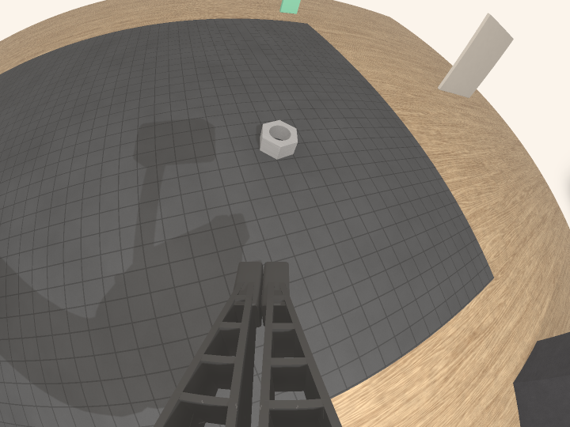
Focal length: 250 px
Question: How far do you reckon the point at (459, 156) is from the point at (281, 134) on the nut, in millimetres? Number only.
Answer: 2038

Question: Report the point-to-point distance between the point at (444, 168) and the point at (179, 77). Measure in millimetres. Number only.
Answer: 1758

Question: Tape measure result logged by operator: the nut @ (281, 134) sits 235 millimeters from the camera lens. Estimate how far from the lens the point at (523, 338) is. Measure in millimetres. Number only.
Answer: 977

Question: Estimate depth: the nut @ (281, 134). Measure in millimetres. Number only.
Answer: 235

